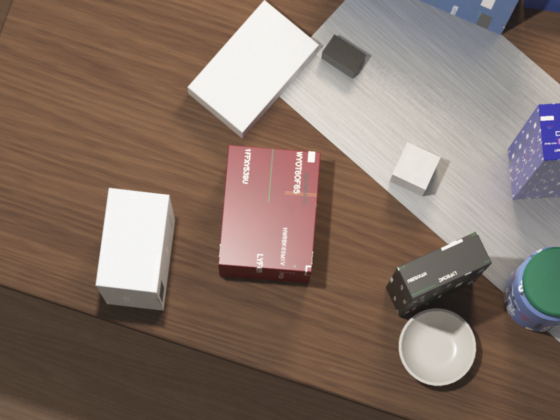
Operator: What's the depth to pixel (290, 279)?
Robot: Pixel (290, 279) has a depth from the camera of 1.98m.
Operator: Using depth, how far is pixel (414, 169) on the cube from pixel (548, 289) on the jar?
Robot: From pixel (414, 169) on the cube to pixel (548, 289) on the jar it is 0.22m.
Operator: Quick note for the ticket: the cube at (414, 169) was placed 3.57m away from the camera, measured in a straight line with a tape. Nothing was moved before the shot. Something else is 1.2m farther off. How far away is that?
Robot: That would be 4.77m.
